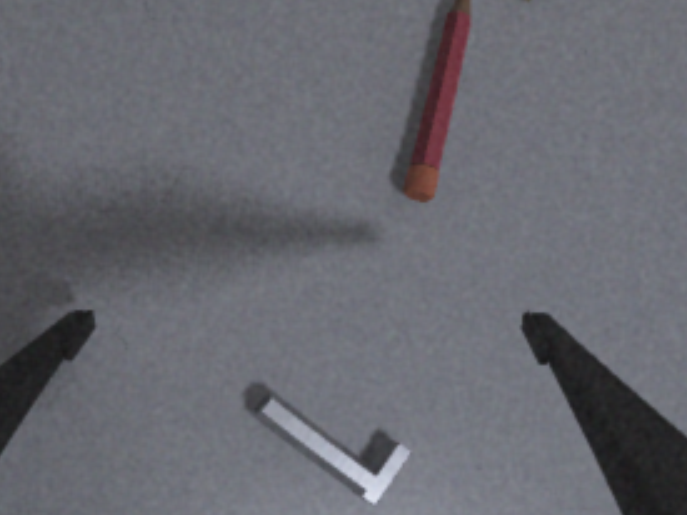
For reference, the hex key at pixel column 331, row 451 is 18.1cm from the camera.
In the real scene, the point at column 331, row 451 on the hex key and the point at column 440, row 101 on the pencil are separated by 12cm, point to point.
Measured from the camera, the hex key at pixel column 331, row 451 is 18.1cm away.
